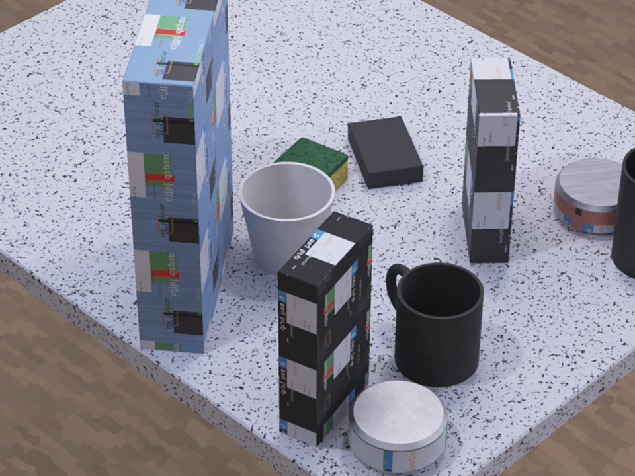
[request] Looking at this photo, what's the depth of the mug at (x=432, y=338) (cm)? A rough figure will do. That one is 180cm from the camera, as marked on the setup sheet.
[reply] 180
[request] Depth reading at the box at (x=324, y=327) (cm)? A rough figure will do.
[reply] 170
